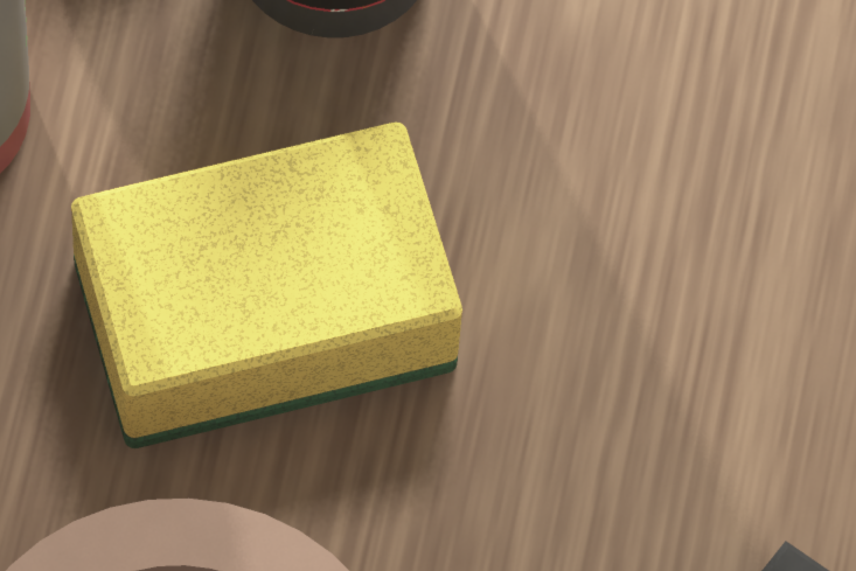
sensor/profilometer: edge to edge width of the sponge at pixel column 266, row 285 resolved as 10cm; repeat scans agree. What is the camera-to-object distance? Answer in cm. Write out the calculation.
Actual size = 10.0 cm (from the question)
Opposite edges: (93, 326), (440, 242)
Size in pixels = √((440 - 93)² + (326 - 242)²) = 357 px
Focal length ≈ 5840 px
Depth = focal length · actual size / size in pixels = 5840 · 10.0 / 357 = 163.6 cm
